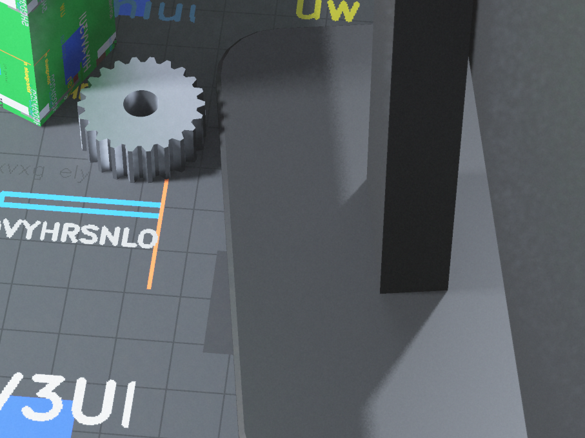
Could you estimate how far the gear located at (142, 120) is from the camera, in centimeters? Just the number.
92.5
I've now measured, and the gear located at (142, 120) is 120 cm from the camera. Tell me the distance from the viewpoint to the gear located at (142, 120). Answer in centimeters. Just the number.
120
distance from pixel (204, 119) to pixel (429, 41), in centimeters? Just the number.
22.7
